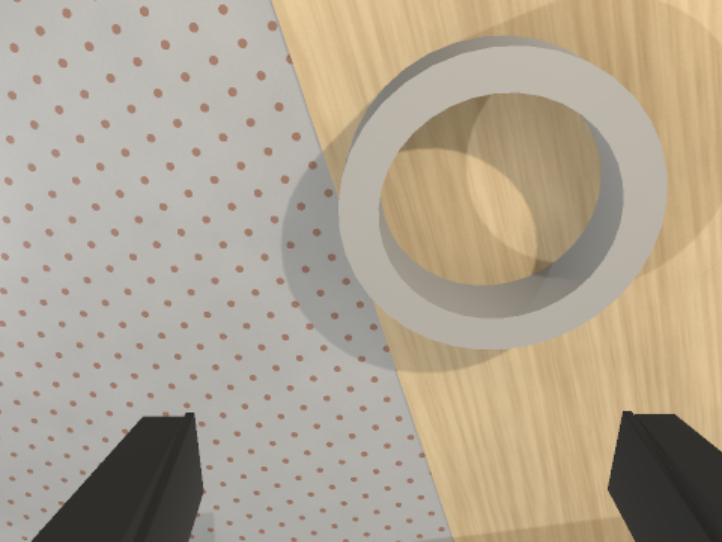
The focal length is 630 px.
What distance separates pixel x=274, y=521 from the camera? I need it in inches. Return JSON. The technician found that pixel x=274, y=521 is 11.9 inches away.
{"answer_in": 11.9}
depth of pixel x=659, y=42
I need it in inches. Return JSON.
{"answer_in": 7.7}
